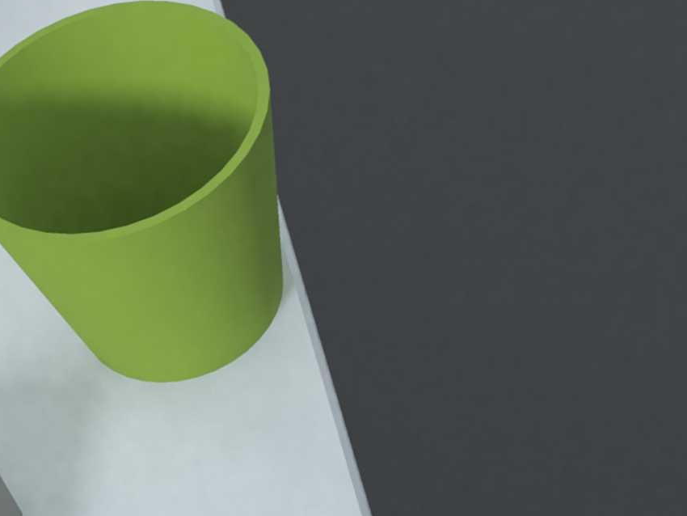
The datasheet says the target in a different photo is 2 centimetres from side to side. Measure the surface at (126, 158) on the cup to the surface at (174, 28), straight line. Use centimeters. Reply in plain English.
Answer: Around 5 cm.
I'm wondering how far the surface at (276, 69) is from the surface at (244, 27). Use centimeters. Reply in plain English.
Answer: I get 6.6 cm.
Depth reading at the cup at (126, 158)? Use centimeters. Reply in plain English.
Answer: I'd say 56.3 cm.
